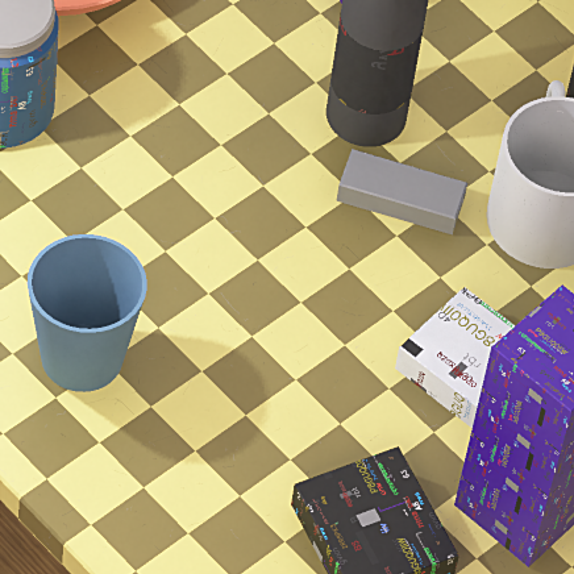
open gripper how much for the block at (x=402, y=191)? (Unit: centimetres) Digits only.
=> 4
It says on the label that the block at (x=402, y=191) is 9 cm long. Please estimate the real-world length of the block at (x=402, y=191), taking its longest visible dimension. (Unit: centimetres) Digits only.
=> 9
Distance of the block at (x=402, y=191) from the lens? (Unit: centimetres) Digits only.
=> 272
